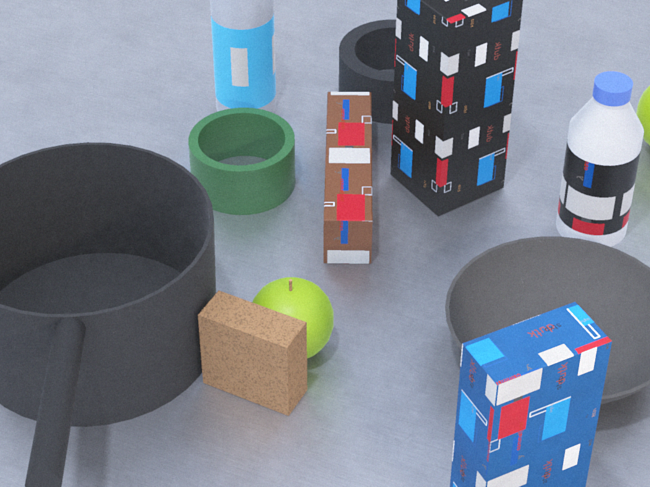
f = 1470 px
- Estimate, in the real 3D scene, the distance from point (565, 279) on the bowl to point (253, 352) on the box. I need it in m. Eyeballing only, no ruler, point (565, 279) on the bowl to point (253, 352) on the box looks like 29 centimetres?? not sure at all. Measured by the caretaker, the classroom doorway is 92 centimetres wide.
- About 0.276 m
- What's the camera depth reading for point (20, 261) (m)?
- About 1.196 m
